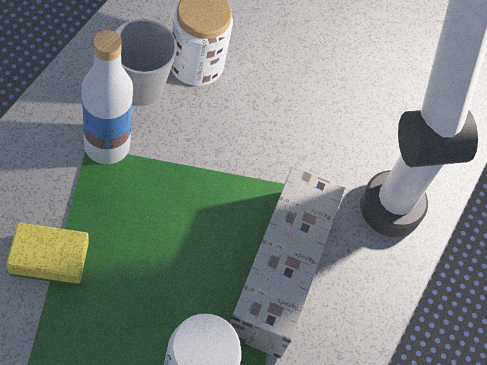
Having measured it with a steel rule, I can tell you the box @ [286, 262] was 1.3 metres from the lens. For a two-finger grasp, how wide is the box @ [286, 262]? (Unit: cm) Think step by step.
Distance = 130.0 cm (as stated)
Opposite edges: (257, 251), (314, 274)
Span in the image = √((314 - 257)² + (274 - 251)²) = 61 px
Focal length ≈ 870 px
Real span = distance × span in the image / focal length = 130.0 × 61 / 870 = 9.1 cm
